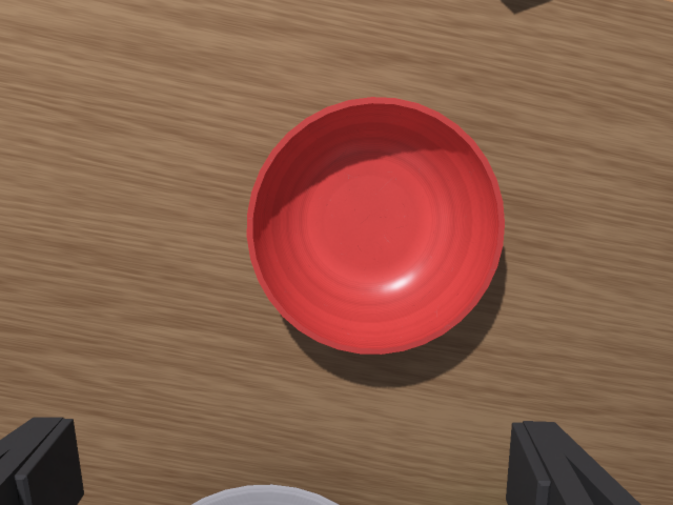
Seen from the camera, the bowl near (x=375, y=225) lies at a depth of 0.342 m.
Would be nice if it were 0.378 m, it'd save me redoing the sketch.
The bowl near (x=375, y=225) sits 0.342 m from the camera.
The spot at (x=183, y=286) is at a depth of 0.347 m.
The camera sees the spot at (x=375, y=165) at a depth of 0.336 m.
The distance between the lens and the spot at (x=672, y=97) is 0.341 m.
